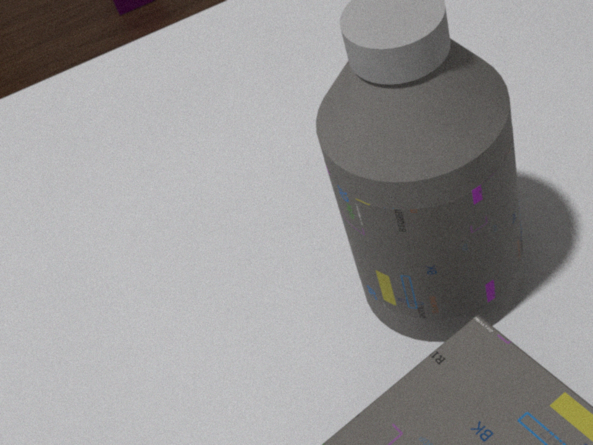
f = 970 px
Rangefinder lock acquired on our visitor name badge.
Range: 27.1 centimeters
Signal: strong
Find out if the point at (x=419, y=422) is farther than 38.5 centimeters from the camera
Nope.

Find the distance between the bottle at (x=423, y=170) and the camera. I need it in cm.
27.9

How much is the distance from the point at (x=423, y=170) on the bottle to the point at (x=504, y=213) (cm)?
4.3

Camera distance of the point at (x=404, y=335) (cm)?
34.8

